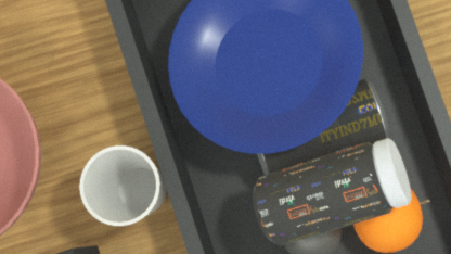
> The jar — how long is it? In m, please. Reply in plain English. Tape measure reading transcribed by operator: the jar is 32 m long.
32 m can't be right. It looks like about 0.132 m.
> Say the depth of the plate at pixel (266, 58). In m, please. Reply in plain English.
The depth is 0.726 m.
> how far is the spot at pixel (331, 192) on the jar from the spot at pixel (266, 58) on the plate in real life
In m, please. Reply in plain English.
Estimated: 0.151 m.
